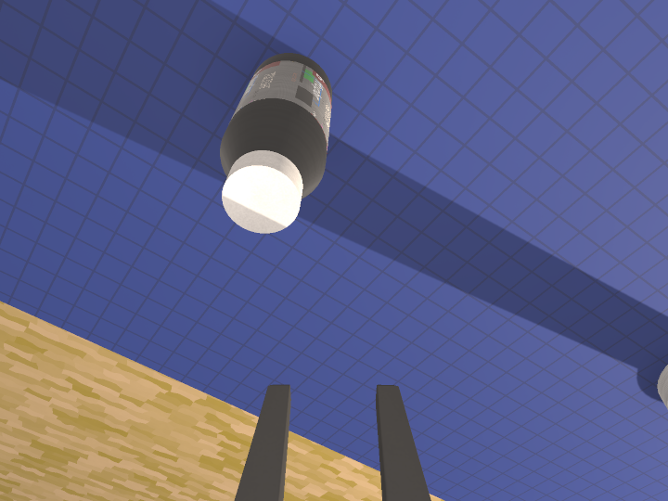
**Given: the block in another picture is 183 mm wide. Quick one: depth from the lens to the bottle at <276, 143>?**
Approx. 207 mm

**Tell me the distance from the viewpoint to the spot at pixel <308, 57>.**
Approx. 283 mm

